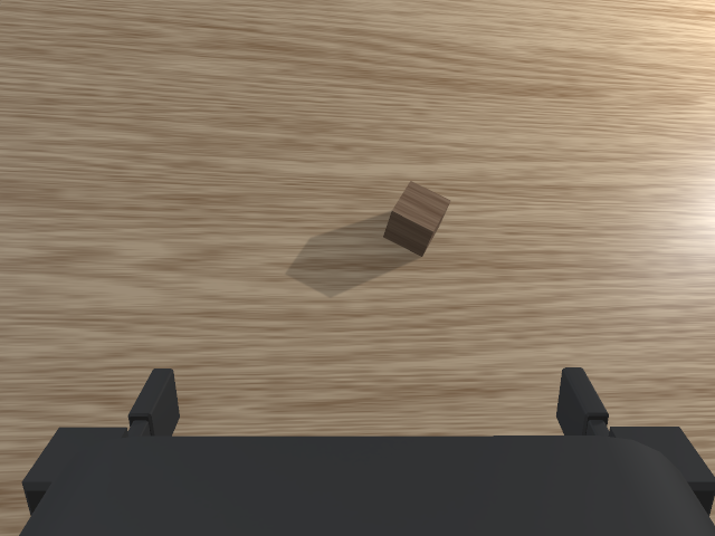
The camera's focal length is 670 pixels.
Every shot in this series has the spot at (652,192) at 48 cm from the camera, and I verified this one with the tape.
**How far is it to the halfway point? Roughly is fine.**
24 cm

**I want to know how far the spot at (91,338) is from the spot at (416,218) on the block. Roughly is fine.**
19 cm

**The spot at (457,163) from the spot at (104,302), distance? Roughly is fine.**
25 cm

